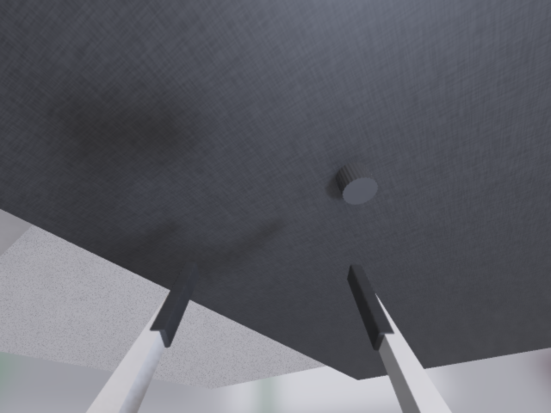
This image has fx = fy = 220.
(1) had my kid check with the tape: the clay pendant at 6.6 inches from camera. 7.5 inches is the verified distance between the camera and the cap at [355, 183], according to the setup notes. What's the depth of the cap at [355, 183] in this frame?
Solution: 7.5 inches
